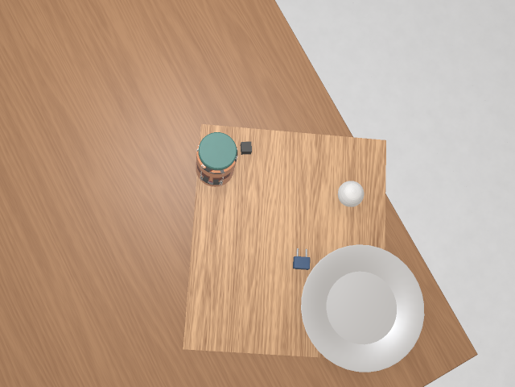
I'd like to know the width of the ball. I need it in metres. approximately 0.05 meters
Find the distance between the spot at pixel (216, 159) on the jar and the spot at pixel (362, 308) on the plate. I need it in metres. approximately 0.45 meters
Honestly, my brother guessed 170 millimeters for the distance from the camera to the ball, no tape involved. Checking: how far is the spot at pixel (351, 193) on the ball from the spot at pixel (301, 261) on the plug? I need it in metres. approximately 0.18 meters
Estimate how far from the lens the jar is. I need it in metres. approximately 1.35 meters
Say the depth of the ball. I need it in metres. approximately 1.46 meters
